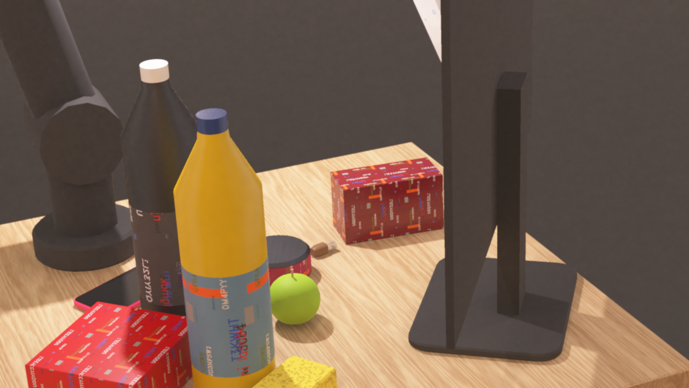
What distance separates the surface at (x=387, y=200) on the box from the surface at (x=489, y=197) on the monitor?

0.31 metres.

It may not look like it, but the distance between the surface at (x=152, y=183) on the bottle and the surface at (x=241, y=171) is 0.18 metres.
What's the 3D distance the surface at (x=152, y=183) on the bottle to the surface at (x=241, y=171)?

0.18 metres.

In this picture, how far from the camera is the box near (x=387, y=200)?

1.75 metres.

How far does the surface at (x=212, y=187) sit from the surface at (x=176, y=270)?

0.23 metres.

